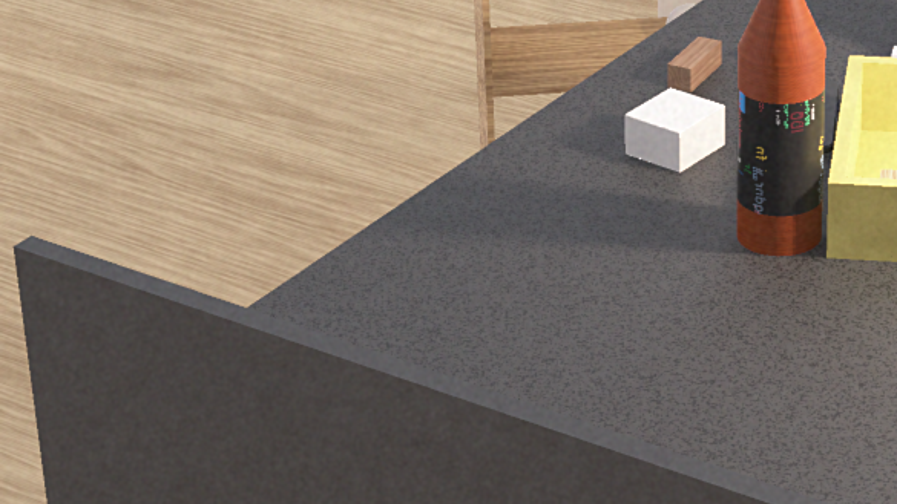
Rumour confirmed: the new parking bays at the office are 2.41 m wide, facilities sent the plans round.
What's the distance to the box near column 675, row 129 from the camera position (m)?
It's about 2.6 m away.
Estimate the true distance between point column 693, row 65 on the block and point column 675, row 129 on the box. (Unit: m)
Looks like 0.18 m.
